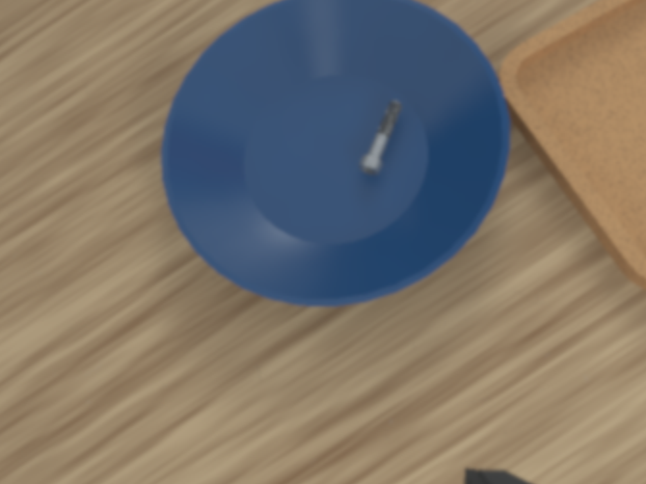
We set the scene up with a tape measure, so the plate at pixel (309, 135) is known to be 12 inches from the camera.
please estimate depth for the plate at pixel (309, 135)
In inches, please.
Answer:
12 inches
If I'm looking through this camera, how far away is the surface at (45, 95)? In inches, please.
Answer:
13.1 inches
